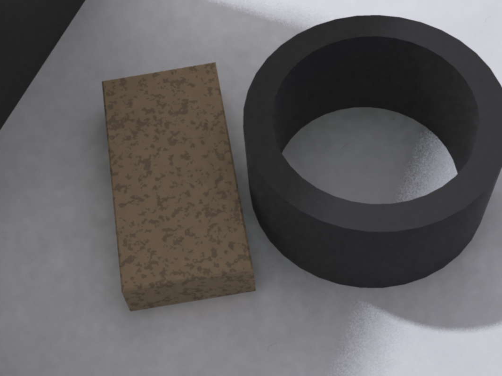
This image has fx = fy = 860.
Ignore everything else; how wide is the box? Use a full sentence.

Width-wise, the box comes in at 5 centimeters.

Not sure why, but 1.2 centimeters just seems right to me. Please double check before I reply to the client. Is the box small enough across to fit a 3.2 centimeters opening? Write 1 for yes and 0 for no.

0

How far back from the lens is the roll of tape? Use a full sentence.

The distance between the lens and the roll of tape is 36.2 centimeters.

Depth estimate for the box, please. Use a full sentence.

Relative to the camera, the box sits at a depth of 34.6 centimeters.

